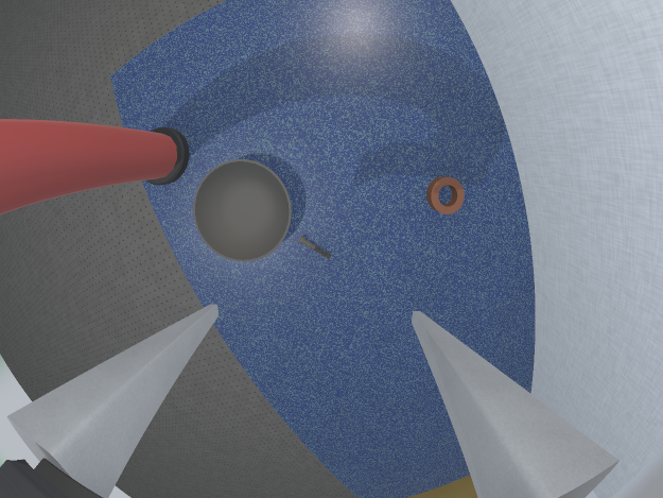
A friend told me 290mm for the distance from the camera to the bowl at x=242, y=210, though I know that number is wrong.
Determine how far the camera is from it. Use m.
0.39 meters

